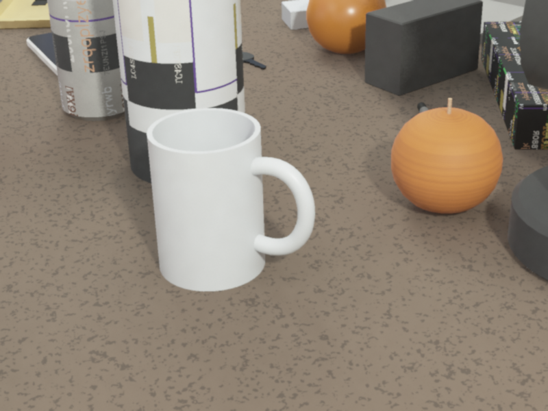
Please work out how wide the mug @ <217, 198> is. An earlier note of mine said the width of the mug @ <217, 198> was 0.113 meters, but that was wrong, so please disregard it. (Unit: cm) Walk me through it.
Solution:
Distance ≈ 54.4 cm
Endpoints: (154, 204), (310, 189)
Span in the image = √((310 − 154)² + (204 − 189)²) = 157 px
Focal length ≈ 960 px
Actual span = distance × span in the image / focal length = 54.4 × 157 / 960 = 8.9 cm
